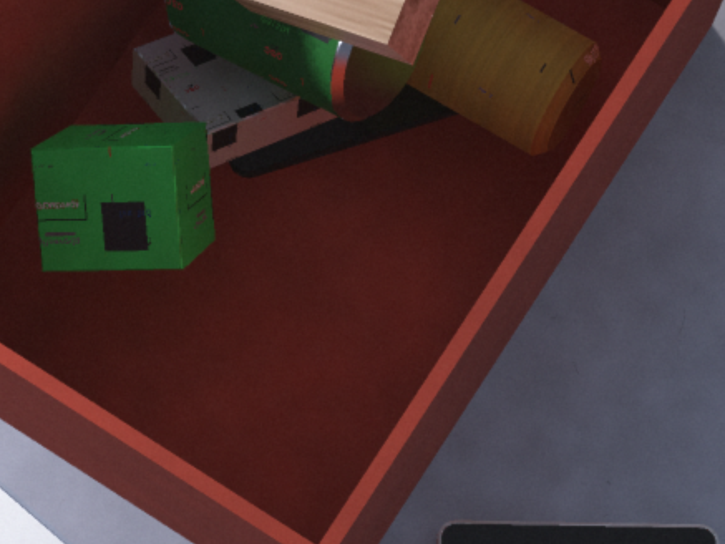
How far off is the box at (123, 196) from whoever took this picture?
105.9 cm

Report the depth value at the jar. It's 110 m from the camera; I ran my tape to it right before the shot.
It looks closer to 110.7 cm, so I'd double-check that 110 m.

